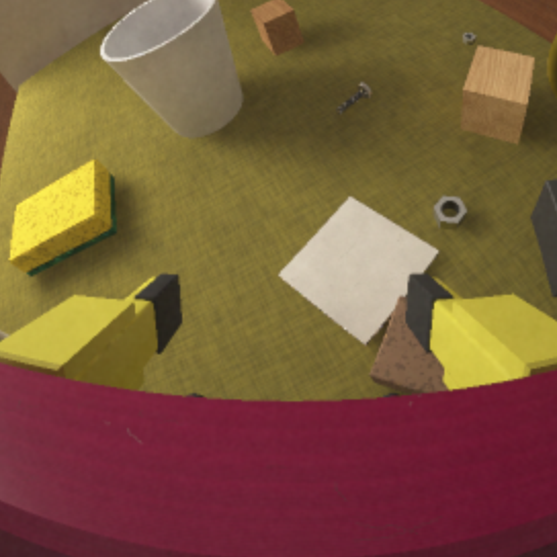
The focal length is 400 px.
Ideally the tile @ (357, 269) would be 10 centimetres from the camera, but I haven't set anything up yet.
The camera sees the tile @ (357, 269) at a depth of 21 centimetres.
